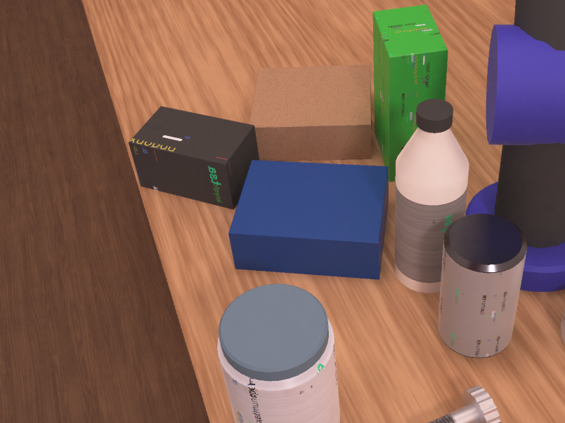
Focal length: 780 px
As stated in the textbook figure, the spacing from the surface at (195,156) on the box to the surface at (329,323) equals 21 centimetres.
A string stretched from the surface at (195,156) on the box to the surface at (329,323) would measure 21 centimetres.
